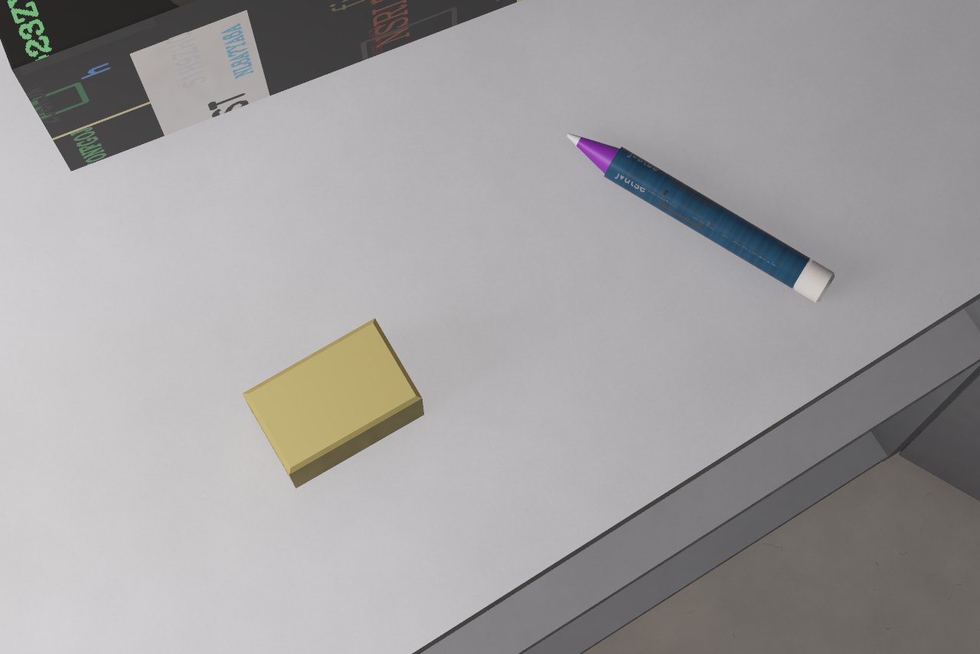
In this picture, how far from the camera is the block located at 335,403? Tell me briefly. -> Looks like 71.3 centimetres.
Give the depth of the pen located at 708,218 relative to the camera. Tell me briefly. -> I'd say 74.5 centimetres.
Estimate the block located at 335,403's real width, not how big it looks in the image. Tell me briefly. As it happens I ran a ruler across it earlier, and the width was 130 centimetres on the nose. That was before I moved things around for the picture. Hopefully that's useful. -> 130 centimetres can't be right. It looks like about 4.5 centimetres.
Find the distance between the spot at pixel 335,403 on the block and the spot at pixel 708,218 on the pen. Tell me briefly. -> Roughly 12.8 centimetres in a straight line.
